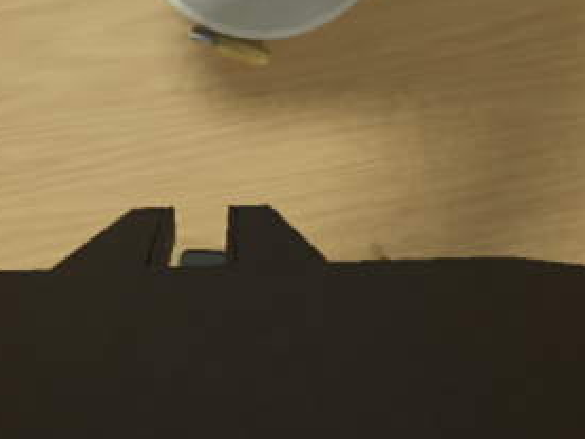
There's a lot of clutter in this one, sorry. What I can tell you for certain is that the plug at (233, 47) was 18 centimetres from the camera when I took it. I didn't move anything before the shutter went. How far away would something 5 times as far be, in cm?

90 centimetres

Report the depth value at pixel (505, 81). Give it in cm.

20.7 centimetres

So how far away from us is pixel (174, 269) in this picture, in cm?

4.4 centimetres

